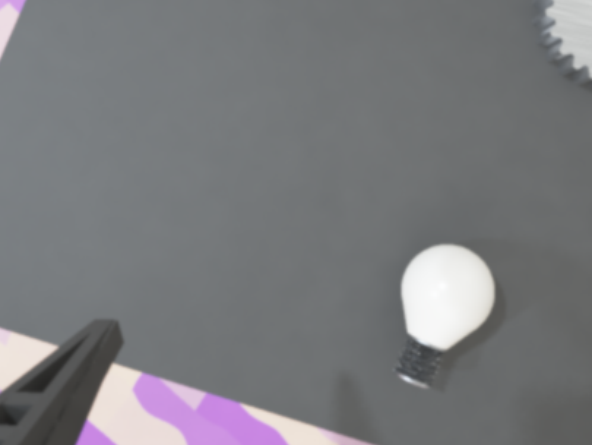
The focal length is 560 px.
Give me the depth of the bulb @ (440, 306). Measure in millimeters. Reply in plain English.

171 mm from the camera.

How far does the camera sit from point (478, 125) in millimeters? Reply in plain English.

I'd estimate 201 mm.

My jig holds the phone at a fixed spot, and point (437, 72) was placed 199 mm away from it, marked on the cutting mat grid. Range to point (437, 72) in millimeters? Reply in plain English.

It's 199 mm.

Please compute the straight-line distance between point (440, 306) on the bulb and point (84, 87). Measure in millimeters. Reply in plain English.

Straight line: 135 mm.

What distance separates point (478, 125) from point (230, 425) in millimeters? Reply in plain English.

138 mm

